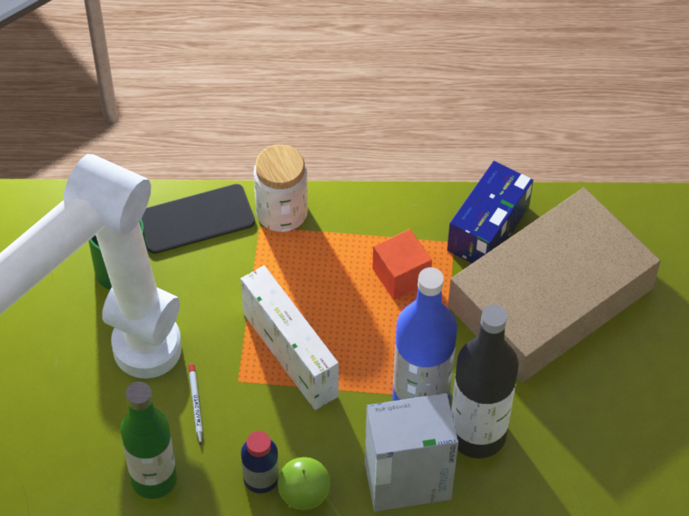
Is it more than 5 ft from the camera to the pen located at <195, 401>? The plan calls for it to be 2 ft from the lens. yes
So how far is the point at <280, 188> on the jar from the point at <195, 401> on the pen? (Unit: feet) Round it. 1 ft
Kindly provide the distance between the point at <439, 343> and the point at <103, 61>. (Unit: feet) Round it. 5 ft
